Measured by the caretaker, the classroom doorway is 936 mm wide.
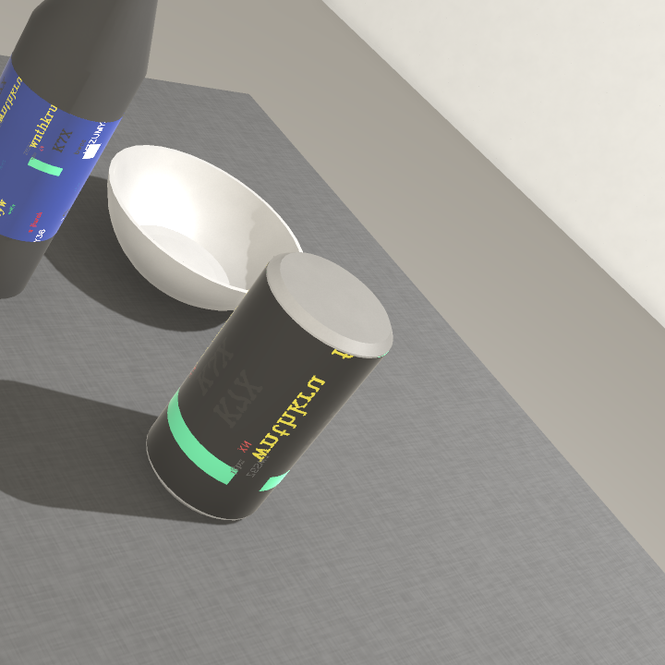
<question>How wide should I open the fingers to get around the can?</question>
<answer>Approximately 64 mm</answer>
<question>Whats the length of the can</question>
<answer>Approximately 132 mm</answer>
